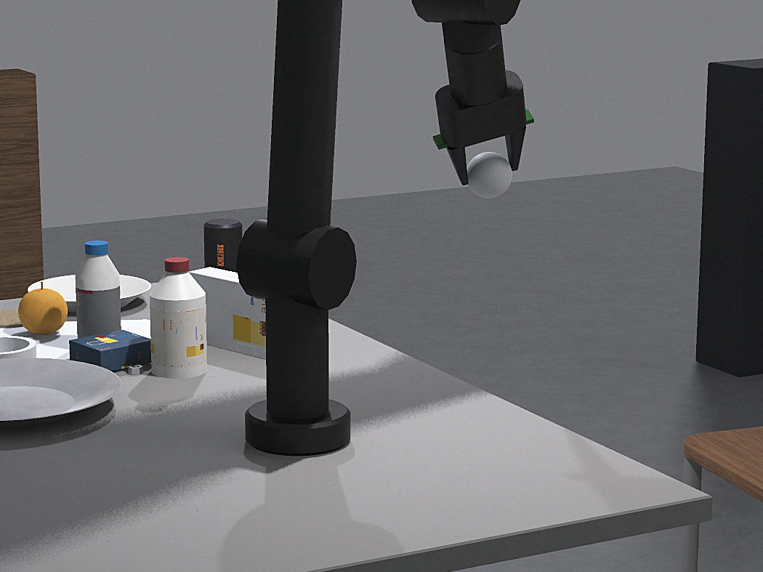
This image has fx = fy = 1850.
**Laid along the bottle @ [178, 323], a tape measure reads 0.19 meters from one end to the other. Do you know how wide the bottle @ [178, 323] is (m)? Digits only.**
0.09

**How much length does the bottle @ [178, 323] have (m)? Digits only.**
0.19

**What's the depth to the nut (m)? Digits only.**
2.93

